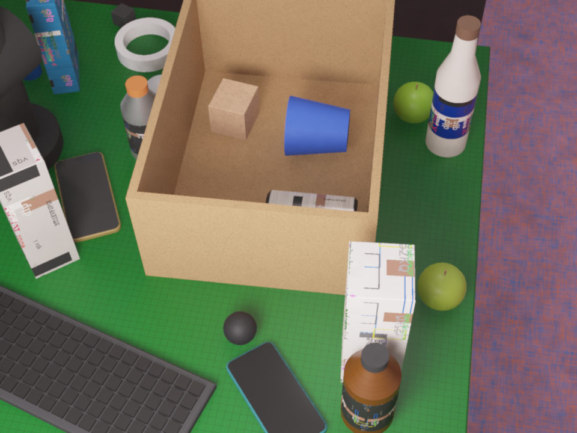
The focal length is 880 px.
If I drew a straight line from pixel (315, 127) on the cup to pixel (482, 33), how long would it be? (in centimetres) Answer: approx. 129 cm
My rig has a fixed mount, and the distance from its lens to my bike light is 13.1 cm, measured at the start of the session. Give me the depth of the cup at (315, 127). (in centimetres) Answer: approx. 124.3 cm
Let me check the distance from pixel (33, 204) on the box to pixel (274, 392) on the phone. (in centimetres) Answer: approx. 37.4 cm
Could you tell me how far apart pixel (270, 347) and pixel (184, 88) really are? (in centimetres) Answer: approx. 40.4 cm
